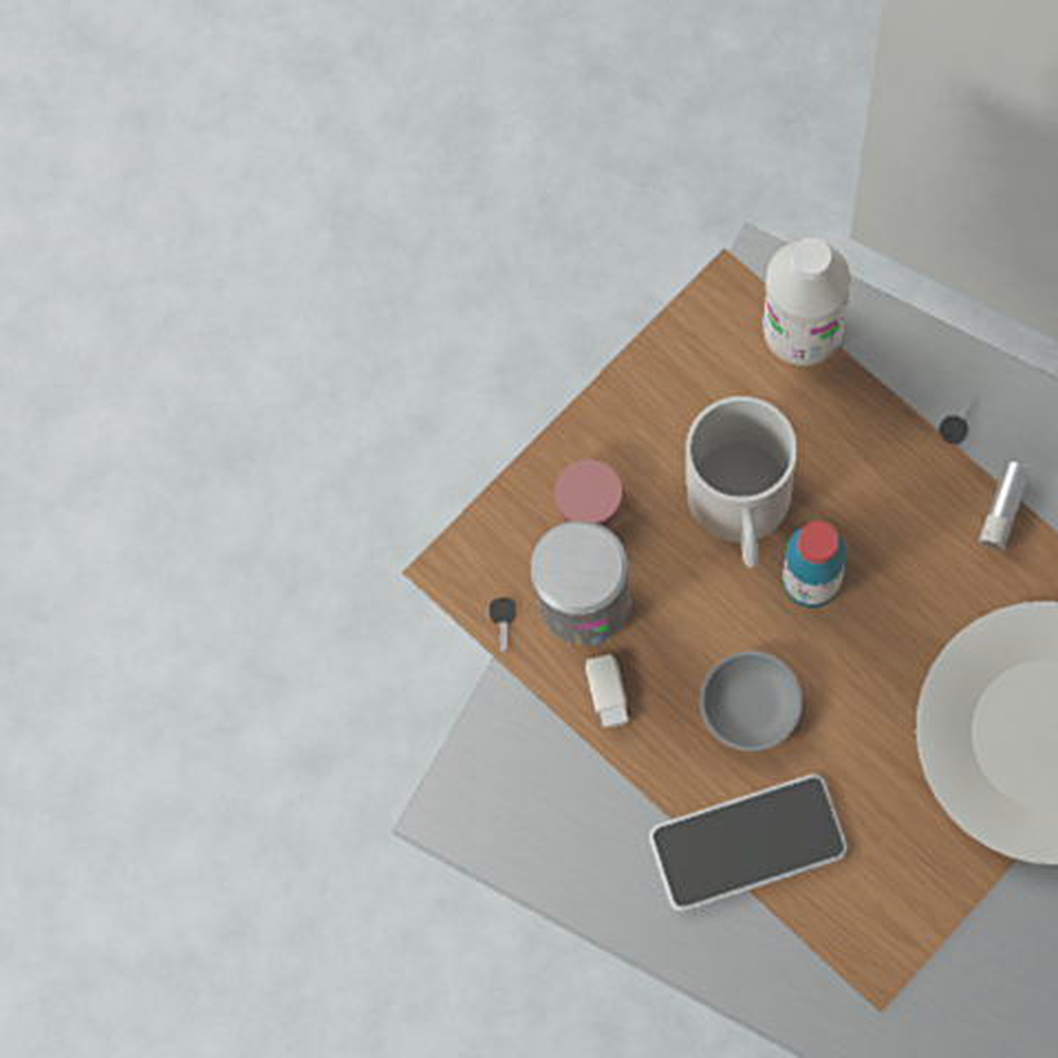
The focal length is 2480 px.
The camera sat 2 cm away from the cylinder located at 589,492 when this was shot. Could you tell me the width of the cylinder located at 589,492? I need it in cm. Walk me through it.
2 cm can't be right, so I'll go by the picture.
Depth: about 199.7 cm
Edges: (556, 494), (620, 494)
Apparent size = 620 - 556 = 64 px
True size = depth * apparent size / focal length = 199.7 * 64 / 2480 = 5.2 cm
